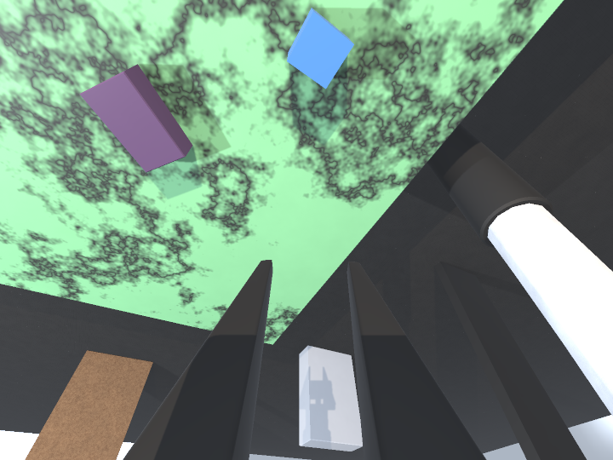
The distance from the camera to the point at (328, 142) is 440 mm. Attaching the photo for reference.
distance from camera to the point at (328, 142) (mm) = 440
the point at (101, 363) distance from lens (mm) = 2622
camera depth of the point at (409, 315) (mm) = 2399
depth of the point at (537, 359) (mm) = 2987
